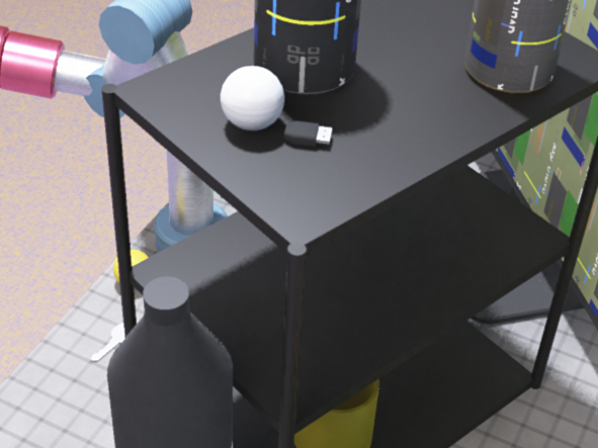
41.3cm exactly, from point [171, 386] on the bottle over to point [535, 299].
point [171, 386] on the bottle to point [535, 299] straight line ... 41.3cm
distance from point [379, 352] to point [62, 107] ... 170.2cm
